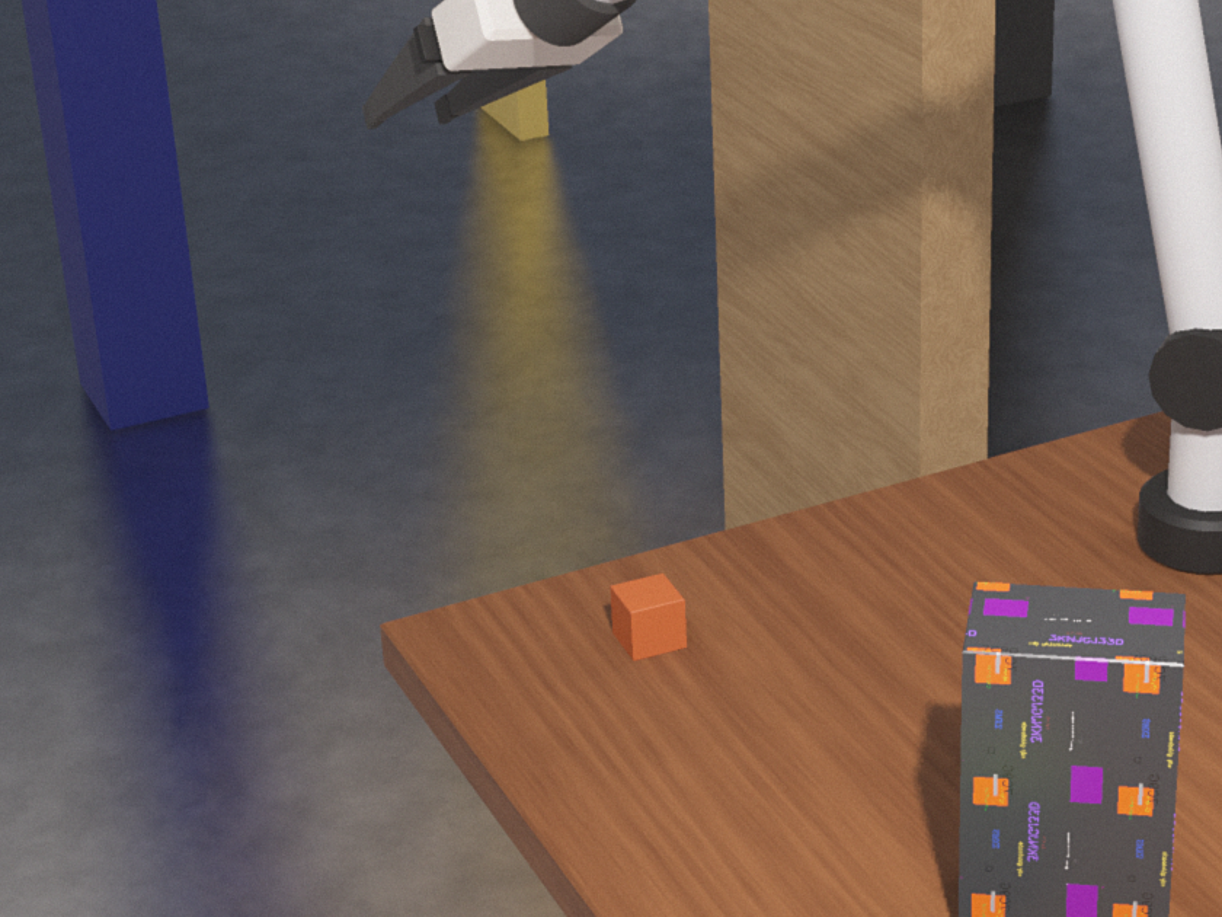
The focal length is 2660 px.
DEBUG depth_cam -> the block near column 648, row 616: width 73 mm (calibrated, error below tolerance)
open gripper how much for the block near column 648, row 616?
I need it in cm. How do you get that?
Real size = 7.3 cm (your figure)
Answer: 7.3 cm
